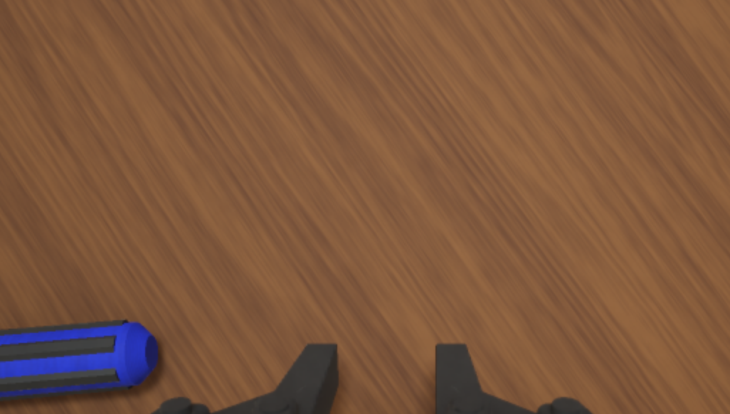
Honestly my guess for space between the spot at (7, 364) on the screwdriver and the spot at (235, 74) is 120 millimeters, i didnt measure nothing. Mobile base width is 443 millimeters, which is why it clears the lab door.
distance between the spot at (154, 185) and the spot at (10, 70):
44 millimeters
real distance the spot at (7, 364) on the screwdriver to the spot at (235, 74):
79 millimeters
